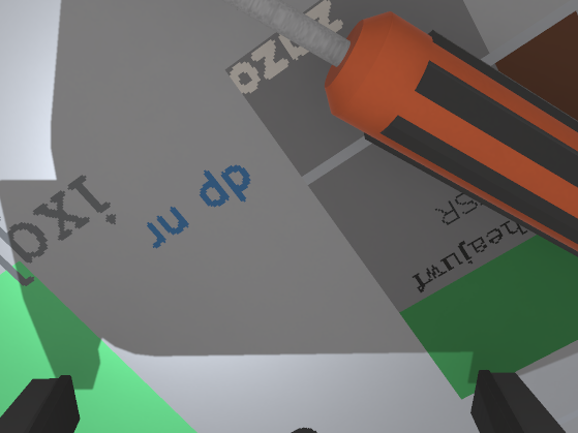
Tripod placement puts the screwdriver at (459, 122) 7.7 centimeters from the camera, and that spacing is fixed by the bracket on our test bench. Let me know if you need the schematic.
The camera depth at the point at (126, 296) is 10.8 centimeters.
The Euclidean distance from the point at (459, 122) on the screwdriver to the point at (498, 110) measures 0.6 centimeters.
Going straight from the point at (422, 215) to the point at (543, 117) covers 3 centimeters.
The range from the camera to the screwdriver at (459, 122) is 7.7 centimeters.
